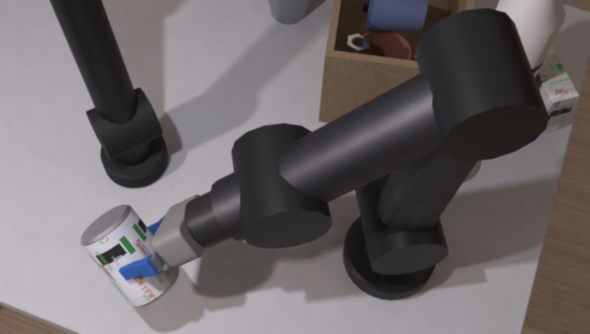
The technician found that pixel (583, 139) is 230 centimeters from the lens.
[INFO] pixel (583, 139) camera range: 230 centimeters
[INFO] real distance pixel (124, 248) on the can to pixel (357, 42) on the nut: 47.7 centimeters
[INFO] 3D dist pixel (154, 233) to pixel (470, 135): 45.3 centimeters
